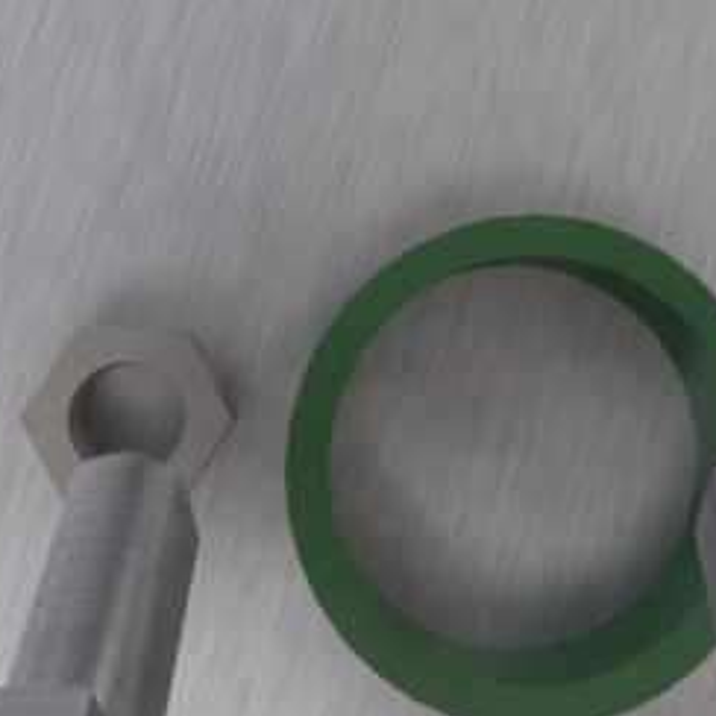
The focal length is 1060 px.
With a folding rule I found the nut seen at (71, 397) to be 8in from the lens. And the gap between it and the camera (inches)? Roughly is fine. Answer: It's 8in.
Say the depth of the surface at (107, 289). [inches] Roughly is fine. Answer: 9in from the camera.
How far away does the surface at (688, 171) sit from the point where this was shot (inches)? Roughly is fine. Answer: 9in from the camera.
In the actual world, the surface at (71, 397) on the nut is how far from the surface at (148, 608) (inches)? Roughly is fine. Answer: It comes to 3in.
